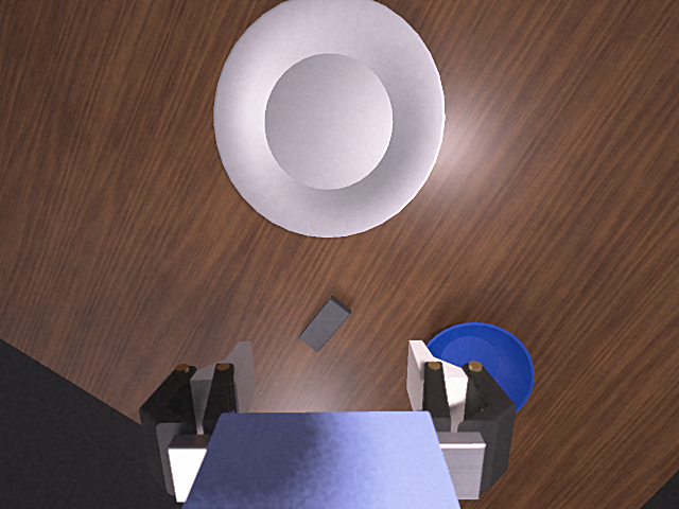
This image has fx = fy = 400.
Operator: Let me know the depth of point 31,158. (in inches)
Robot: approx. 19.8 in
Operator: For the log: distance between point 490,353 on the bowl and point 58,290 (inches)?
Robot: approx. 22 in
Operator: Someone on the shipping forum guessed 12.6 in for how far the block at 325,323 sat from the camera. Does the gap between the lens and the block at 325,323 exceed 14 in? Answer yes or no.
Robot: yes
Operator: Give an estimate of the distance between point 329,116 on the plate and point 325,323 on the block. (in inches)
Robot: approx. 9.3 in
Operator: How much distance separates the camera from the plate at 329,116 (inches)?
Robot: approx. 17.1 in
